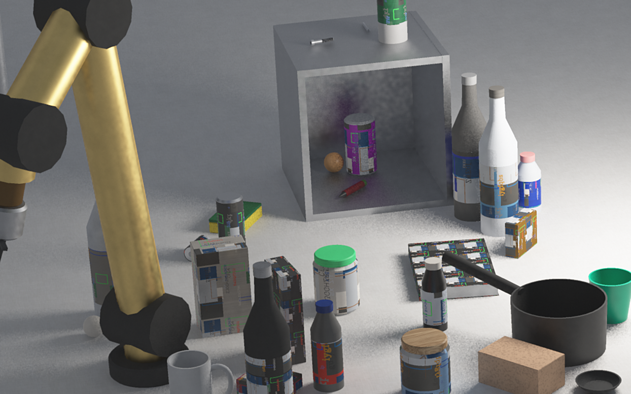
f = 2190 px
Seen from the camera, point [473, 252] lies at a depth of 13.8ft.
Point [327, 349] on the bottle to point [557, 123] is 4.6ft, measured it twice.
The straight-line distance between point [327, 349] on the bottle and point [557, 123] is 4.6ft.
